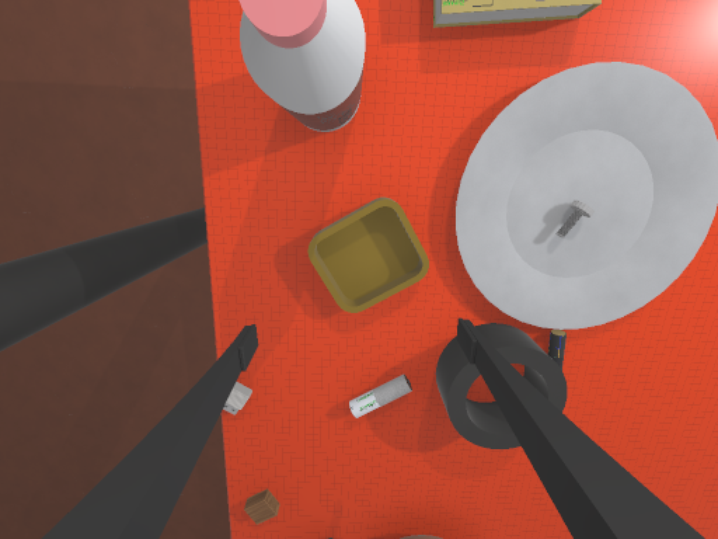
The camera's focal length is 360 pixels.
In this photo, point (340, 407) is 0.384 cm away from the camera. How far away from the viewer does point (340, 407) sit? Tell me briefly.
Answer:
0.384 cm can't be right. It looks like about 0.384 m.
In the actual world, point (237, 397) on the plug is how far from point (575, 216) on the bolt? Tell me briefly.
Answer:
Around 0.365 m.
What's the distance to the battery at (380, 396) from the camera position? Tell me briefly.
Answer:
0.361 m, roughly.
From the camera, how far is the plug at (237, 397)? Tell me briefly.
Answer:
0.365 m or so.
